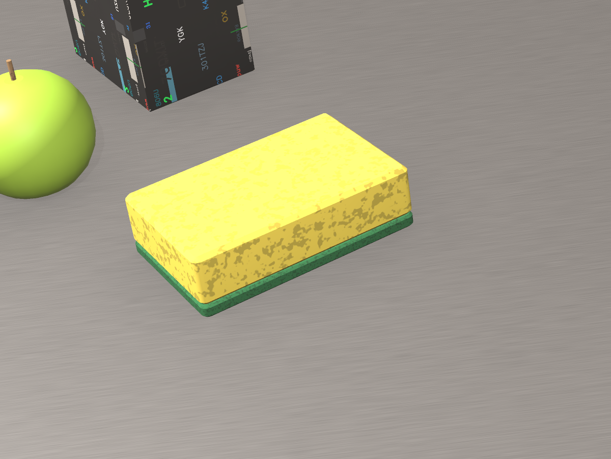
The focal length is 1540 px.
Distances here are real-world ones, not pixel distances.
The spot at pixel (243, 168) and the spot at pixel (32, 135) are 10 cm apart.
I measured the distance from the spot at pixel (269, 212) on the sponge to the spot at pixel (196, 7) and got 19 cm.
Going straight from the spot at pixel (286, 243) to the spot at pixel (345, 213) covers 3 cm.
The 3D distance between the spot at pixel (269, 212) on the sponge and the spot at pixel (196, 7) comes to 19 cm.
